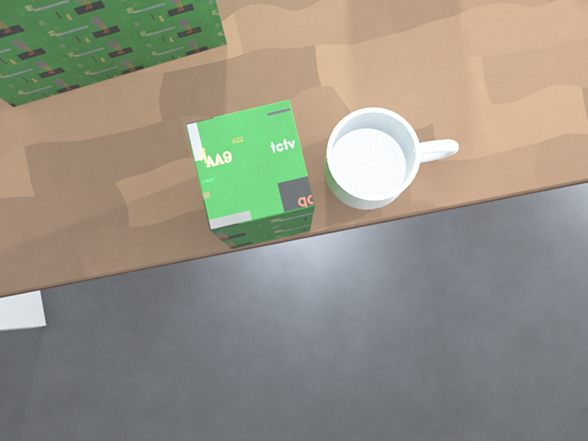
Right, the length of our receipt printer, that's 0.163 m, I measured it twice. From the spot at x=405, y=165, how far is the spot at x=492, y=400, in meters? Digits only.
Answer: 0.86
